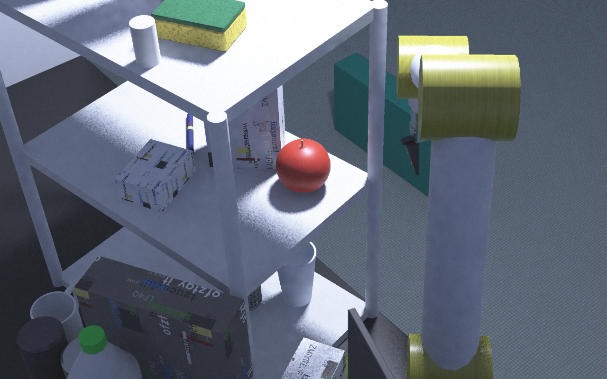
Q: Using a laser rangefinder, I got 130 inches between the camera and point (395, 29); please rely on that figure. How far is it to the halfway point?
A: 65 inches
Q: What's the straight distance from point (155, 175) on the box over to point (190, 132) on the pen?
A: 4.7 inches
